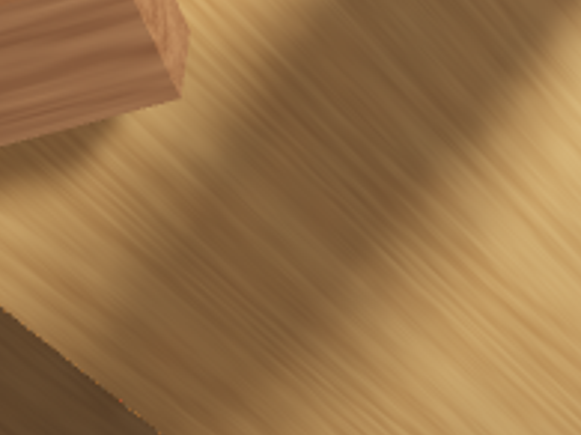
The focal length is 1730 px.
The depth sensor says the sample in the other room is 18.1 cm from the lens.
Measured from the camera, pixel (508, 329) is 59.7 cm away.
